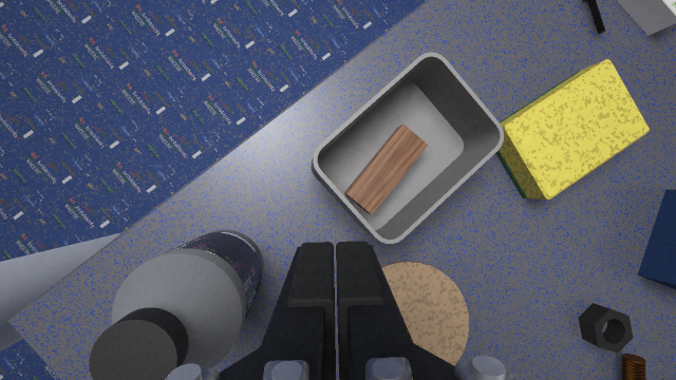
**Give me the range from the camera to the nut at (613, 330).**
30 cm

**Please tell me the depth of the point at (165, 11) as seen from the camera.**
107.7 cm

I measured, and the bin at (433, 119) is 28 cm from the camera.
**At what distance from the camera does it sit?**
28 cm

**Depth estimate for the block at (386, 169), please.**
25.7 cm

